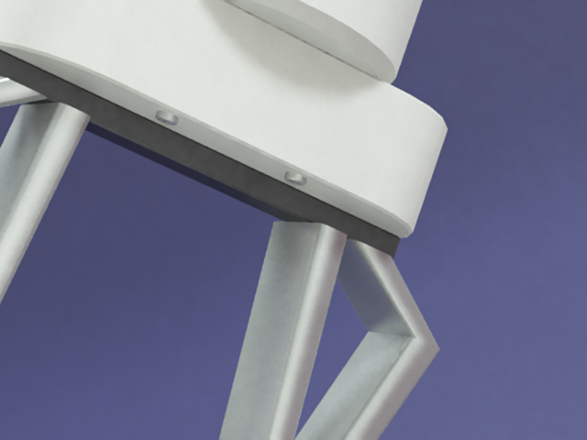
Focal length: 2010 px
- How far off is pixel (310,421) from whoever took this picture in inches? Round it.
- 19in.
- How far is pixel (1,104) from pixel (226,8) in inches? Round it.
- 2in.
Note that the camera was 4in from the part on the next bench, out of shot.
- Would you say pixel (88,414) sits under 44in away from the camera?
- Nope.
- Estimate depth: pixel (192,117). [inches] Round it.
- 16in.
